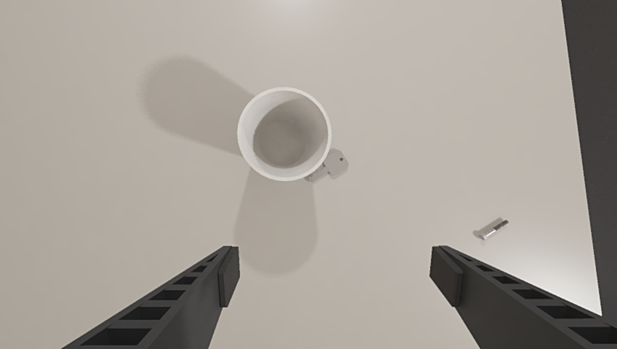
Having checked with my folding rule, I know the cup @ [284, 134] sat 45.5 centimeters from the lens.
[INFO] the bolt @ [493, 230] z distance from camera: 49.2 centimeters
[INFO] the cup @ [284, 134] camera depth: 45.5 centimeters
